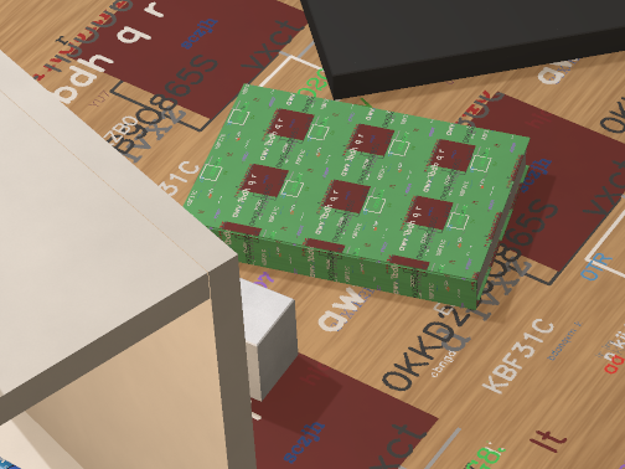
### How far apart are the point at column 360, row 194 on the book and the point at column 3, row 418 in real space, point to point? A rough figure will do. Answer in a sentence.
Taking depth into account, the point at column 360, row 194 on the book and the point at column 3, row 418 are 49 cm apart.

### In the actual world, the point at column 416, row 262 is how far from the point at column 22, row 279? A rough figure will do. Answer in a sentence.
As the crow flies, the point at column 416, row 262 to the point at column 22, row 279 is 42 cm.

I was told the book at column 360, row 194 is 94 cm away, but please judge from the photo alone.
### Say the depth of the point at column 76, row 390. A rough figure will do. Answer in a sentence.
The distance from the camera to the point at column 76, row 390 is 136 cm.

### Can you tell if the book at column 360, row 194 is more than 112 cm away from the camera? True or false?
True.

